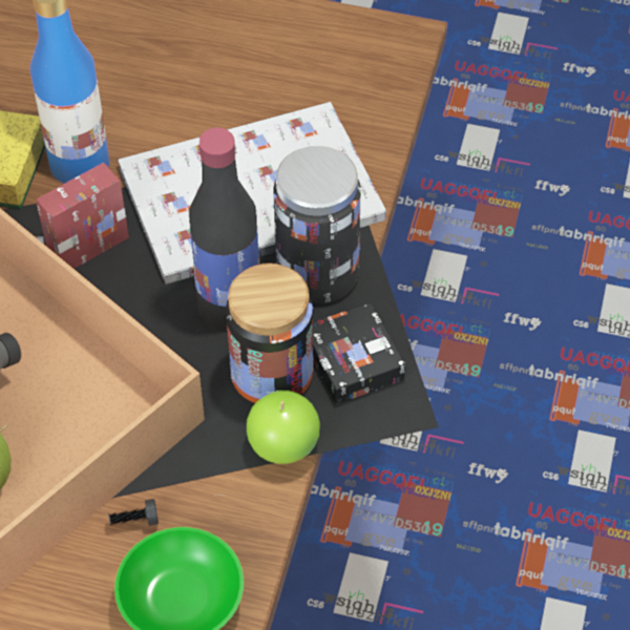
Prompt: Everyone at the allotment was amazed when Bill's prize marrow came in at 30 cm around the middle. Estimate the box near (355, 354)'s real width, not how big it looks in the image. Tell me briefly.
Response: In reality, the box near (355, 354) is 7 cm wide.

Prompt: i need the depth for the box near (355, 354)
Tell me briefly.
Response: The camera sees the box near (355, 354) at a depth of 147 cm.

